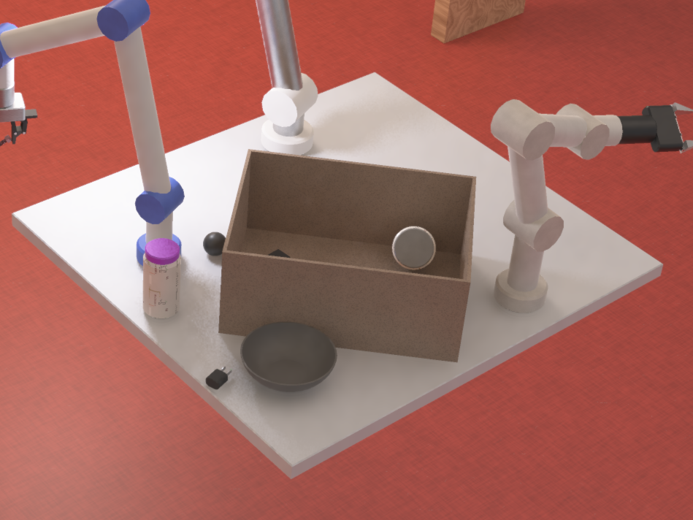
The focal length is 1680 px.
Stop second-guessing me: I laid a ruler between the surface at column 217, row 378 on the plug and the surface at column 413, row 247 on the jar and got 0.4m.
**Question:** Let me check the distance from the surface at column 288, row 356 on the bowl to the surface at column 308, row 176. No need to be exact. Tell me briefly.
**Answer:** Straight line: 0.4m.

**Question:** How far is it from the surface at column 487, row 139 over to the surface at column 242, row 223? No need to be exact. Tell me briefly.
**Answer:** It comes to 1.8m.

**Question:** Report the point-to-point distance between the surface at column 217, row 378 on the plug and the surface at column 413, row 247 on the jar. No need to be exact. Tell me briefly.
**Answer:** The answer is 0.4m.

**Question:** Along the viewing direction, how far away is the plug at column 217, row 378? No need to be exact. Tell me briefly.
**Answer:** It's 2.6m away.

